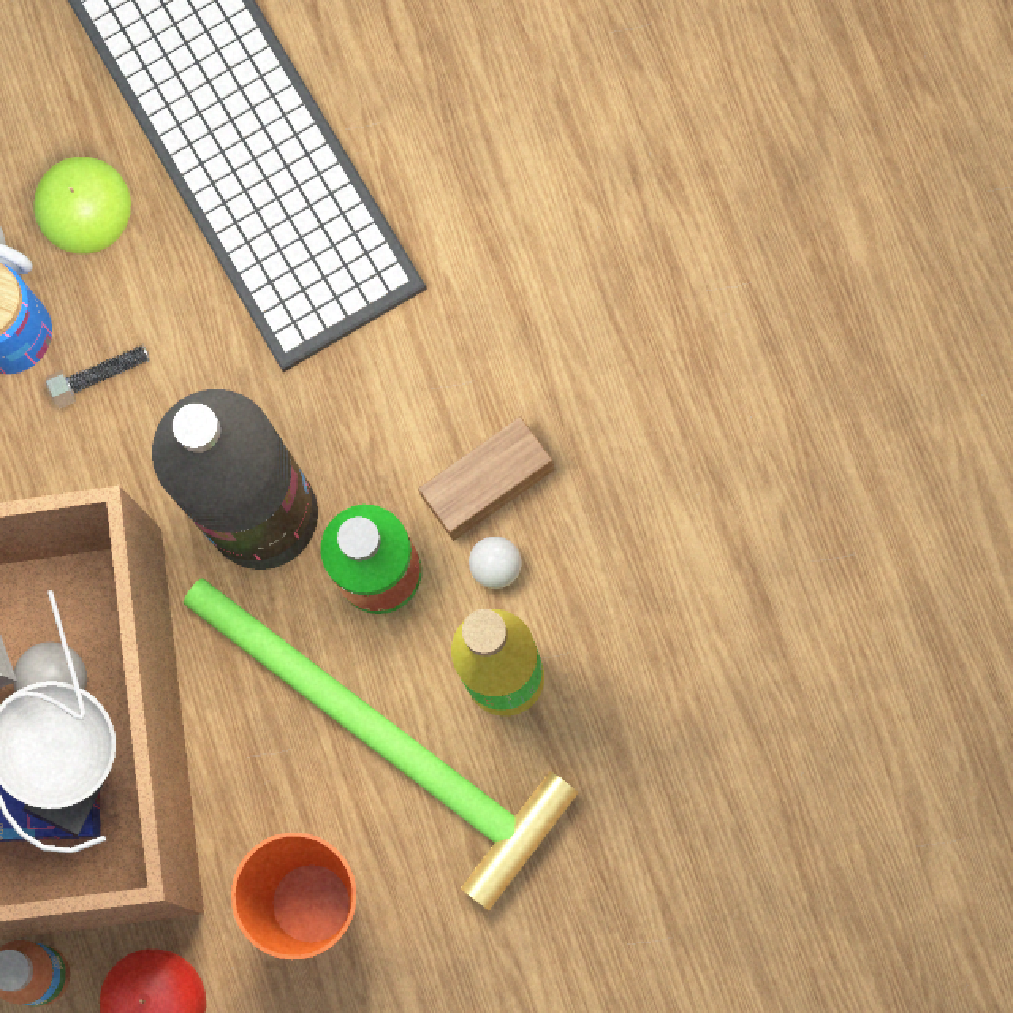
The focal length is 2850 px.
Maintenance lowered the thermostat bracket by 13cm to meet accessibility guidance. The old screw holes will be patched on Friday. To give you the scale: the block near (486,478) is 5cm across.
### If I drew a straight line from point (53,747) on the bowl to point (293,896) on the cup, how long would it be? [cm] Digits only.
23

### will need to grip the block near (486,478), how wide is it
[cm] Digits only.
5

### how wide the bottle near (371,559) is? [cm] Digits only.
7

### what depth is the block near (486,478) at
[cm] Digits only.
229

